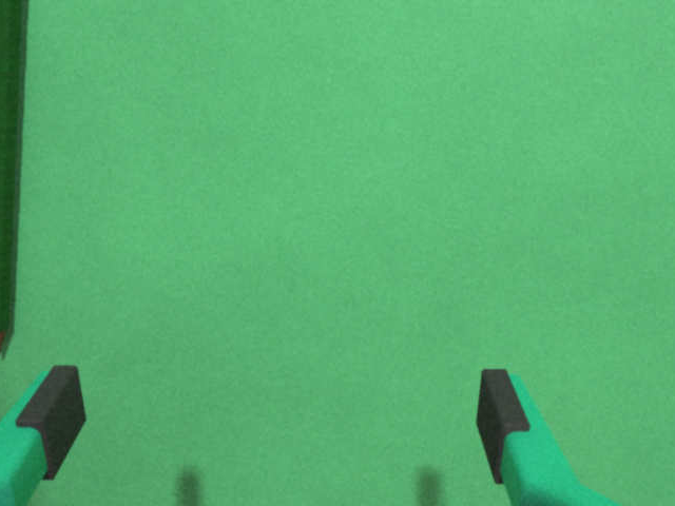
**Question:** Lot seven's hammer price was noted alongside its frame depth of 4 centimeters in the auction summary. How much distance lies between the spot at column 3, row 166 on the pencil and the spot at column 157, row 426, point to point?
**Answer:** 11.1 centimeters.

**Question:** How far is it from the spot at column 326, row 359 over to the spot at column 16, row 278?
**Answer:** 11.4 centimeters.

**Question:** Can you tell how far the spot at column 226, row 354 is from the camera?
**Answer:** 24.5 centimeters.

